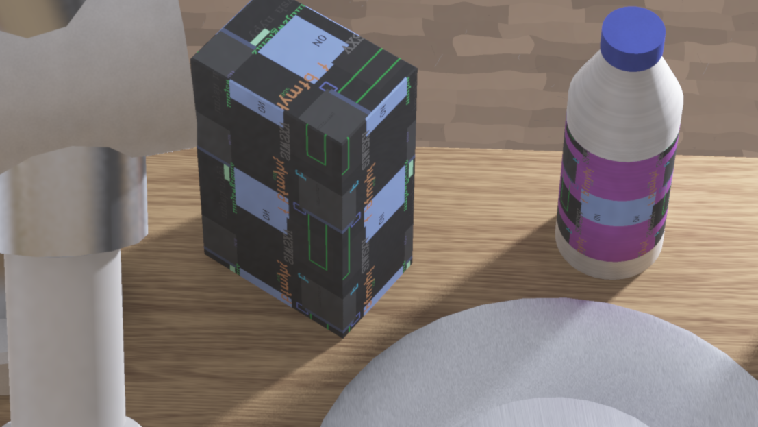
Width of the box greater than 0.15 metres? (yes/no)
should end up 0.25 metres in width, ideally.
no

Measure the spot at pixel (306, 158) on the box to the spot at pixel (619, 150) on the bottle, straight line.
0.15 metres

